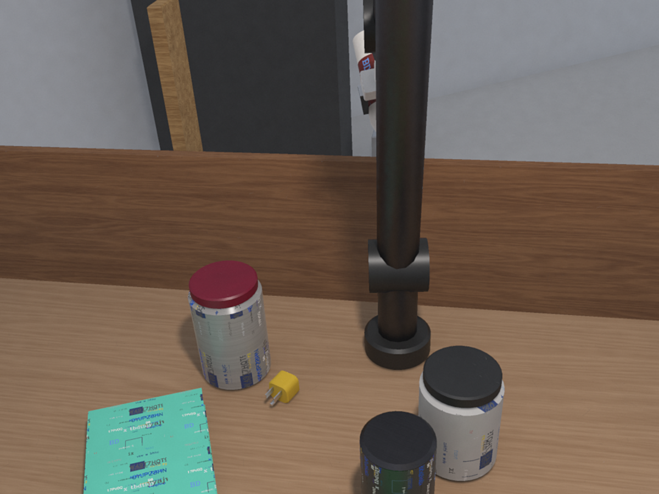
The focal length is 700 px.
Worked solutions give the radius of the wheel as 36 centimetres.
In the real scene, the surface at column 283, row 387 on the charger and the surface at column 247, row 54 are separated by 211 centimetres, point to point.
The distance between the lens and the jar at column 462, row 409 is 69.6 centimetres.
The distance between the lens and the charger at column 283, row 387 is 84.9 centimetres.
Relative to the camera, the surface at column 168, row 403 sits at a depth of 83.4 centimetres.
